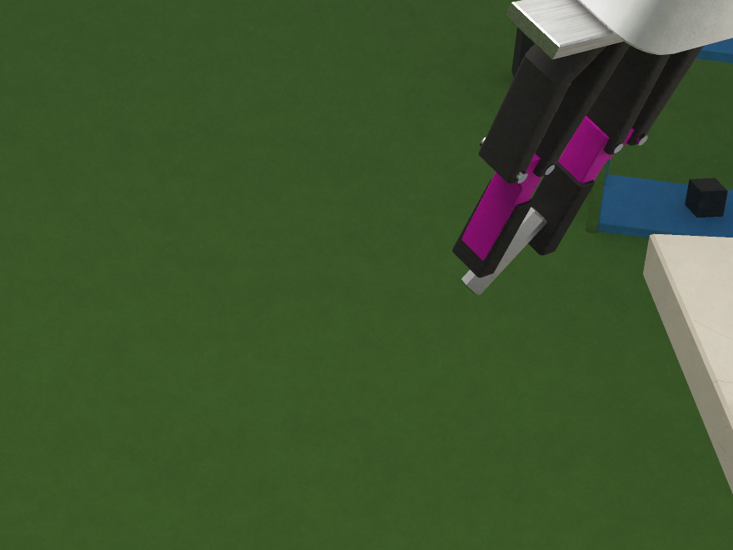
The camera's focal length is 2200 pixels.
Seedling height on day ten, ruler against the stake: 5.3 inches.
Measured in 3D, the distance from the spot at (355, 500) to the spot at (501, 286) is 20.9 inches.
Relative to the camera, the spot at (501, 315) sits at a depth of 104.4 inches.
